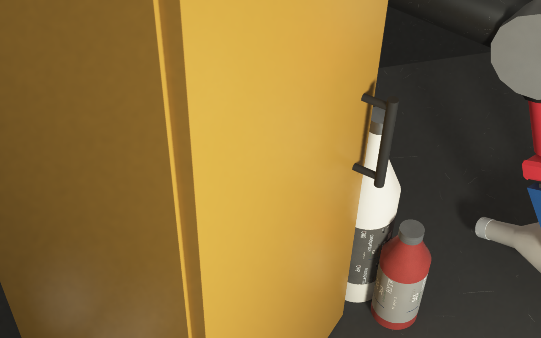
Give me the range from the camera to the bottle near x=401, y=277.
~36.2 inches

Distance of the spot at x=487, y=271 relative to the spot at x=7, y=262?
~25.9 inches

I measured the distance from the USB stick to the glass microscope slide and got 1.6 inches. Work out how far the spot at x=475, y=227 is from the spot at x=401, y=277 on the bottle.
~10.2 inches

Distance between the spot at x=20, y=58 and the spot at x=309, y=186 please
~11.3 inches

